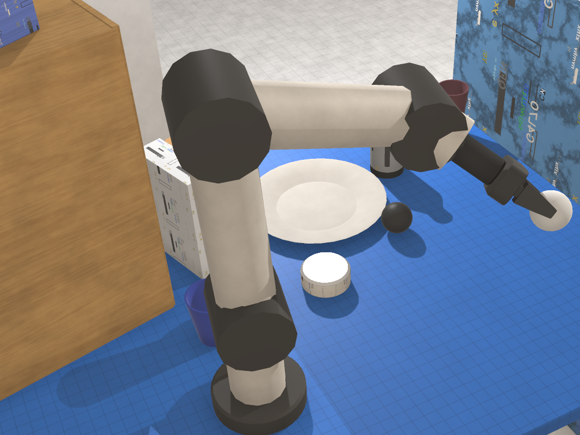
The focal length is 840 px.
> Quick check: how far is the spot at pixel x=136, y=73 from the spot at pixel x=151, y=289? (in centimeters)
~132.3 centimetres
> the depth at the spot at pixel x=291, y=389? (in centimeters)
~122.6 centimetres
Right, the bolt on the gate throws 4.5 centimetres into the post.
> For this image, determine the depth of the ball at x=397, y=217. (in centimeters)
~150.5 centimetres
